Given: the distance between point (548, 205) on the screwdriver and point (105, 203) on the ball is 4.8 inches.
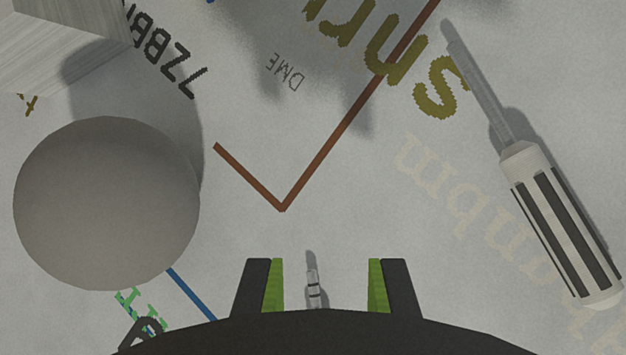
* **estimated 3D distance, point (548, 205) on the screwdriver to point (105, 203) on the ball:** 4.8 inches
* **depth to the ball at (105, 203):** 6 inches
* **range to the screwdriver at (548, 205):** 5.5 inches
